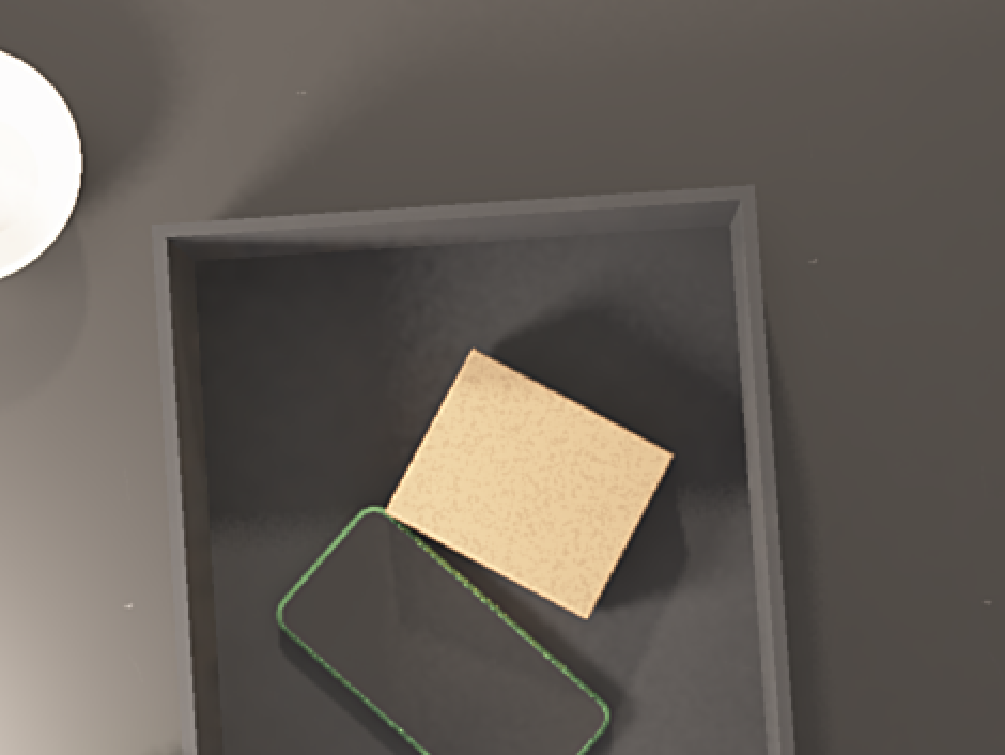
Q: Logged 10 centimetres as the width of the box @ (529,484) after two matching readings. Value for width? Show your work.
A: Real span = 10.0 cm (given)
There's nothing to calculate: the width is 10.0 cm.
